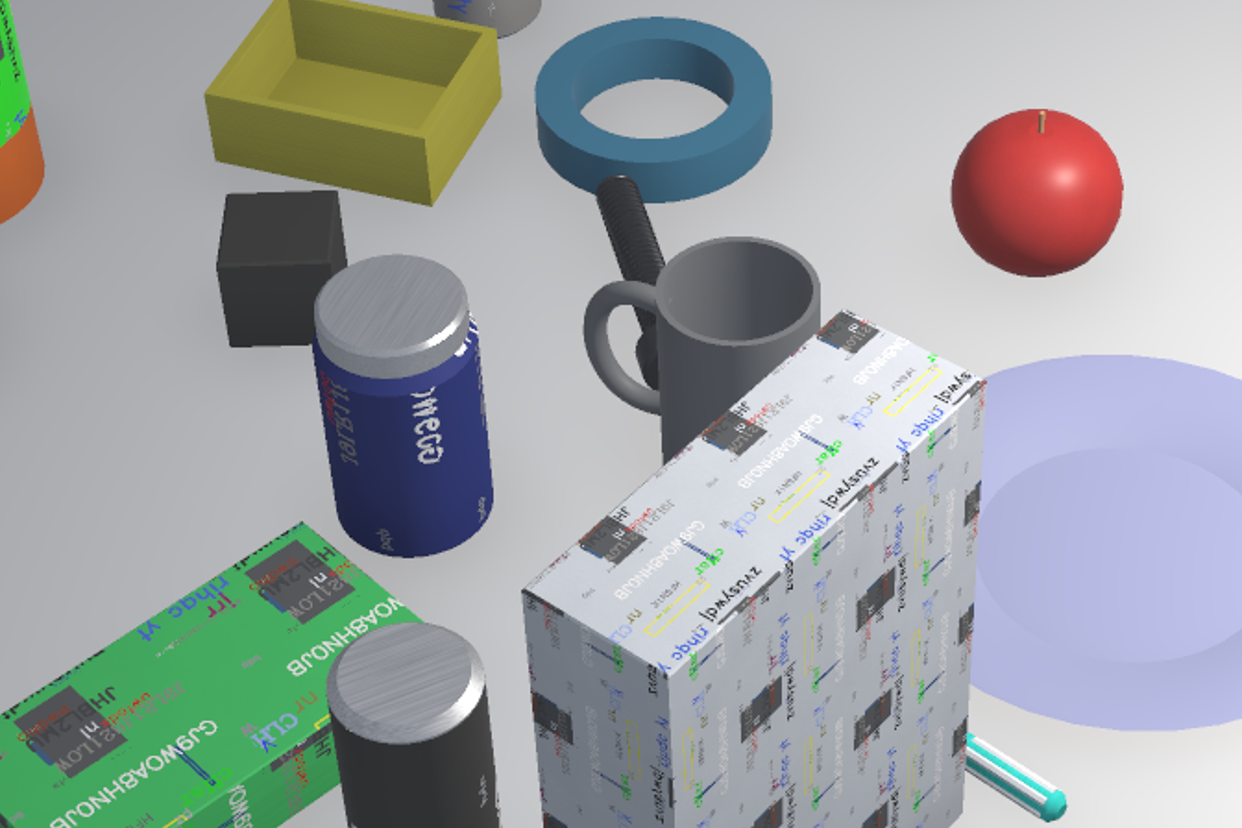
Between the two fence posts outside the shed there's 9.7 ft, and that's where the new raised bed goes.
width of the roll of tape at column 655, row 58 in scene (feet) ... 0.4
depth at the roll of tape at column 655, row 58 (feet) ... 4.8
